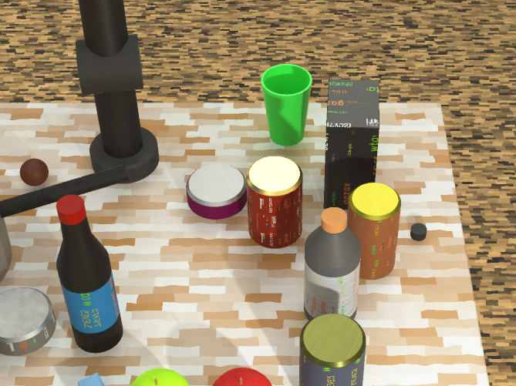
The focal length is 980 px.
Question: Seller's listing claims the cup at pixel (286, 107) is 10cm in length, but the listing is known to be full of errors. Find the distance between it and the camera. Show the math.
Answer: Real size ≈ 12.2 cm
Opposite edges: (283, 64), (296, 143)
Size in pixels = √((296 - 283)² + (143 - 64)²) = 80 px
Depth = focal length · real size / size in pixels = 980 · 12.2 / 80 = 149.4 cm
